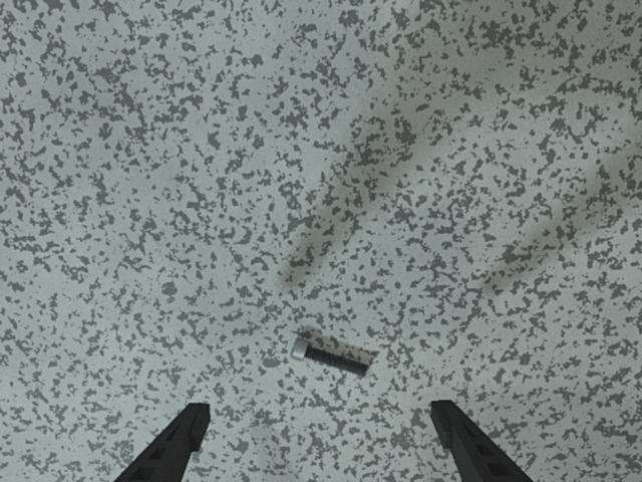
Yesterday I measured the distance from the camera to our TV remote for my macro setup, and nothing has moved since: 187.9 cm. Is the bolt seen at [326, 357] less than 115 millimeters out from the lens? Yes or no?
no

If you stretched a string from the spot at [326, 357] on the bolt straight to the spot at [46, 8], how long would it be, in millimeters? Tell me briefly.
approx 150 millimeters

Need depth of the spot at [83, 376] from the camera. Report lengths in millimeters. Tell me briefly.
184 millimeters or so.

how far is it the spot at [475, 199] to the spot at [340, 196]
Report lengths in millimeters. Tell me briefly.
47 millimeters or so.

